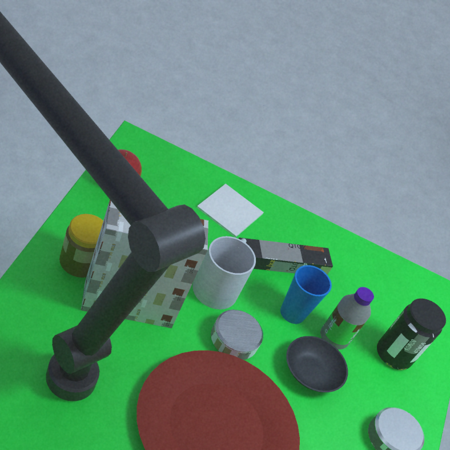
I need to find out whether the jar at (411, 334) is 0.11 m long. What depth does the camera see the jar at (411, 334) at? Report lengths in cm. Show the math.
True size ≈ 13.9 cm
Opposite edges: (385, 363), (436, 304)
Size in pixels = sqrt((436 - 385)^2 + (363 - 304)^2) = 78 px
Focal length ≈ 840 px
Distance = focal length * true size / size in pixels = 840 * 13.9 / 78 = 149.7 cm
